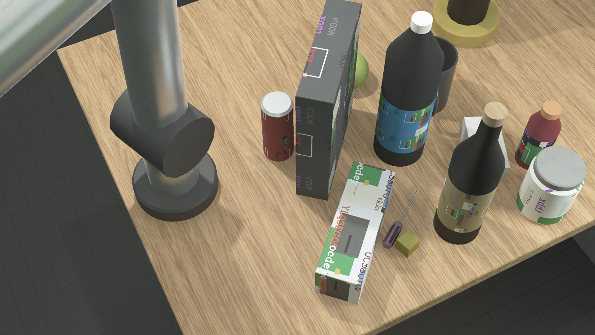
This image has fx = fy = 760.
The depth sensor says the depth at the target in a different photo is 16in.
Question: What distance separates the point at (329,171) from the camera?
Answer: 47in or so.

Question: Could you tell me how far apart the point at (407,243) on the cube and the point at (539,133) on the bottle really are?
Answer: ~11in

